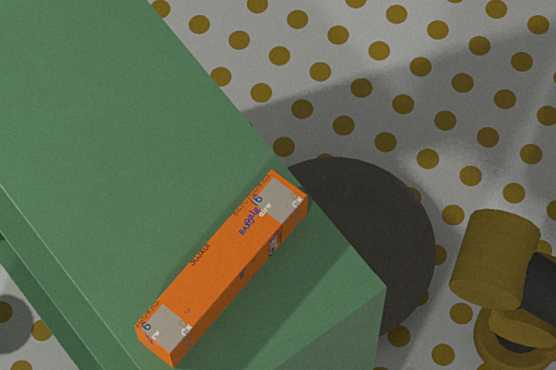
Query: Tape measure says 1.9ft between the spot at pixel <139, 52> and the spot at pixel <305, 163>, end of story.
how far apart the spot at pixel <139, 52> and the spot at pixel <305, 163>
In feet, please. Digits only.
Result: 1.9
